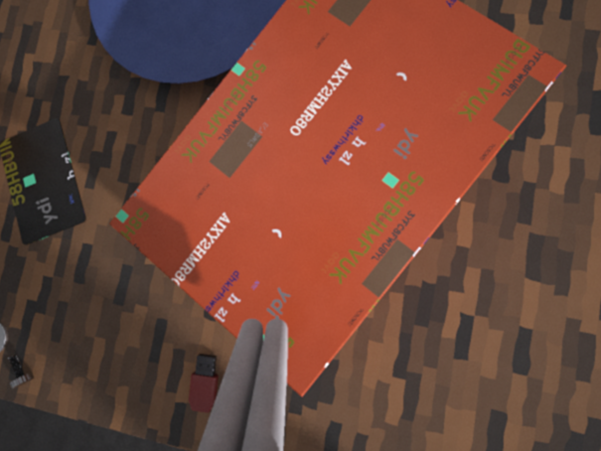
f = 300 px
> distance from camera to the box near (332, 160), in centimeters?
Close to 12.7 cm.
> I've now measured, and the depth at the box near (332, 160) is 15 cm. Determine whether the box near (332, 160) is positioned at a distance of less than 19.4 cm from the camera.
yep
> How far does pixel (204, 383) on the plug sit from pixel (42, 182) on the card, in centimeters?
Straight line: 22.8 cm.
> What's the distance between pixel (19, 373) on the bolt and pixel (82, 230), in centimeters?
Straight line: 12.5 cm.
